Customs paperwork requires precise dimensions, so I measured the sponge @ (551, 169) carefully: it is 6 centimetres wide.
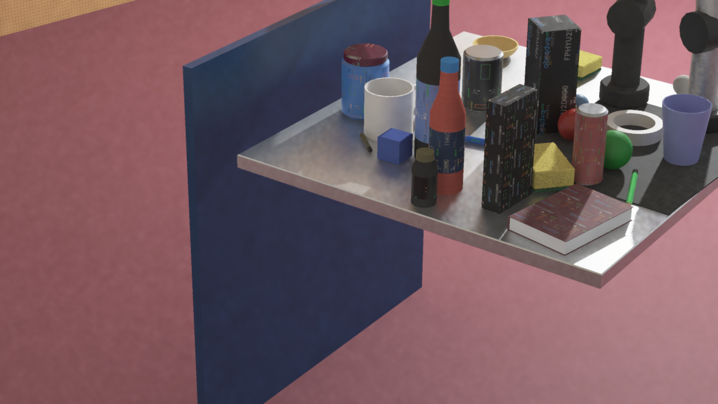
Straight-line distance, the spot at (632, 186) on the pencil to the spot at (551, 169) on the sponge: 13 centimetres.
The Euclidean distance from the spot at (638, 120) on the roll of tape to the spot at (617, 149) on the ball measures 20 centimetres.
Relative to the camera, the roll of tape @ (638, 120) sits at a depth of 267 centimetres.
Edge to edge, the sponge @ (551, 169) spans 6 centimetres.
